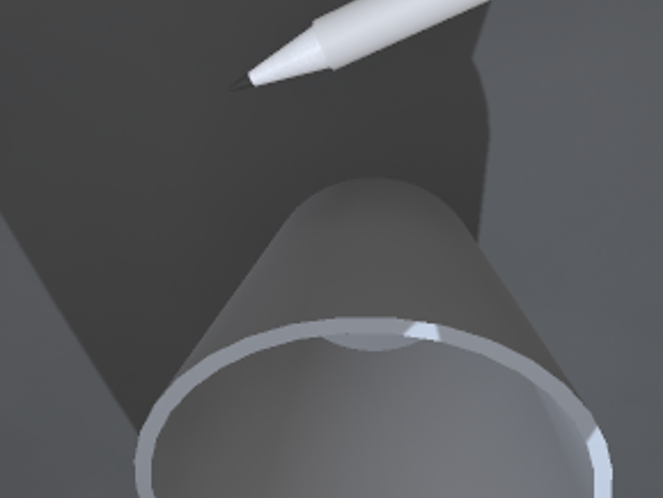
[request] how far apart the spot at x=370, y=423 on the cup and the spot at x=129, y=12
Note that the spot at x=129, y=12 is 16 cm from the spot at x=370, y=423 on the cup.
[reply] 16 cm
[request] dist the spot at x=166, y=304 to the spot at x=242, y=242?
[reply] 4.6 cm
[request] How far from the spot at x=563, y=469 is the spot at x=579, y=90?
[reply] 11.8 cm
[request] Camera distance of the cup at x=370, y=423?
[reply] 21.8 cm
